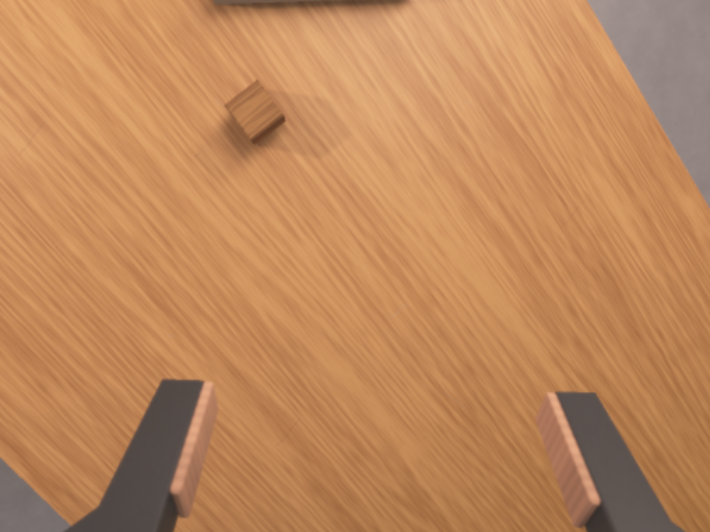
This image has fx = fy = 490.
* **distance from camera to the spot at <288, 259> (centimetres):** 32.8
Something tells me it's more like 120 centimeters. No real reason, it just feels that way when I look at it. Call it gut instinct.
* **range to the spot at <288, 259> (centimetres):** 32.8
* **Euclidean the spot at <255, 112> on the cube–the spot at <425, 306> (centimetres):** 17.1
